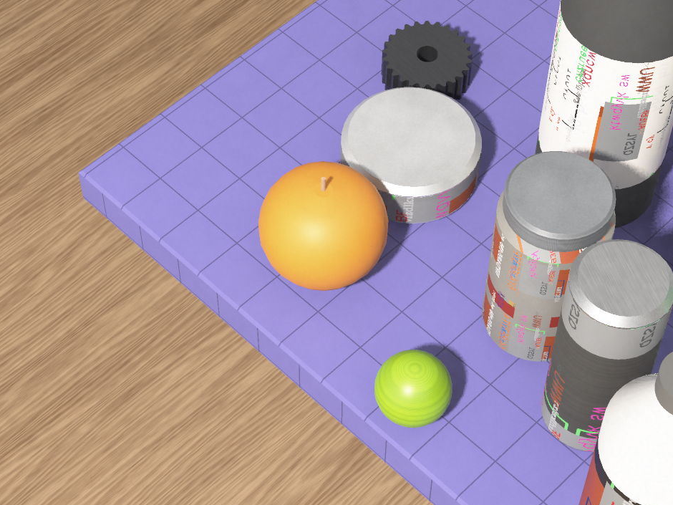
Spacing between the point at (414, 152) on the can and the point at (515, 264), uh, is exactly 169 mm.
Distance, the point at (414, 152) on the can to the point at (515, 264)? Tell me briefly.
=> It comes to 169 mm.
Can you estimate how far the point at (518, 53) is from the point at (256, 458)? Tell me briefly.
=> Straight line: 1200 mm.
